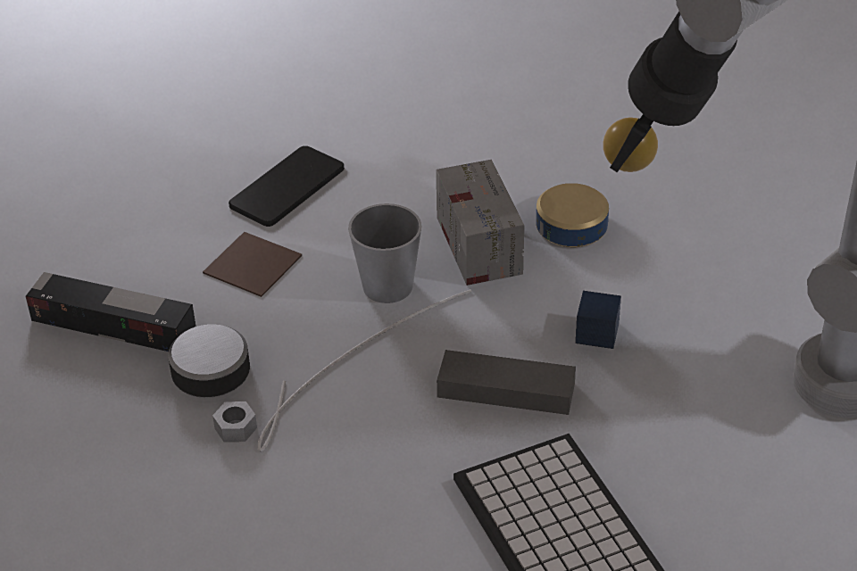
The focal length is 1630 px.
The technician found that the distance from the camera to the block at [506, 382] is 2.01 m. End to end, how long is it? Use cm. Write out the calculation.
Distance from the camera = 201.0 cm (given)
Opposite edges: (438, 372), (572, 390)
Apparent span = √((572 - 438)² + (390 - 372)²) = 135 px
Physical span = distance from the camera × apparent span / focal length = 201.0 × 135 / 1630 = 16.6 cm
